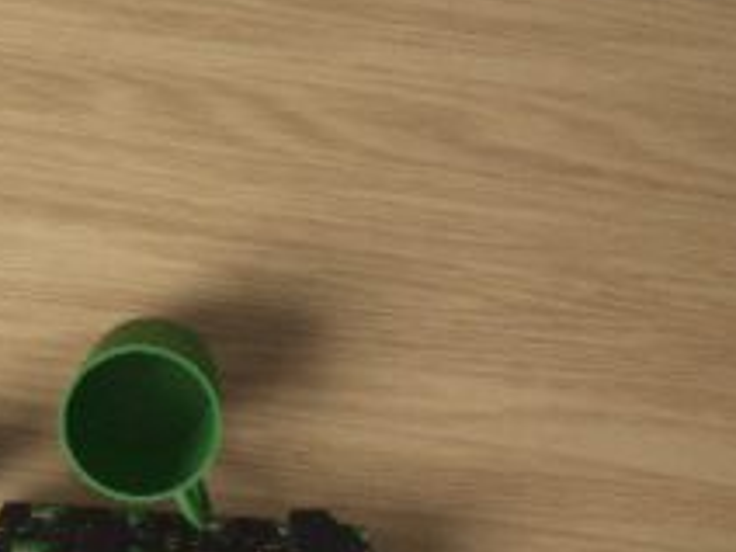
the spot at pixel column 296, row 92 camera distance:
0.459 m.
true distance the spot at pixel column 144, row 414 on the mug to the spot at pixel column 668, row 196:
0.345 m.
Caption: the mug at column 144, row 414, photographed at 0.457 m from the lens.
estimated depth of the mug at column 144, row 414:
0.457 m.
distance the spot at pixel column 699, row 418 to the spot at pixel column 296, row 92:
0.328 m.
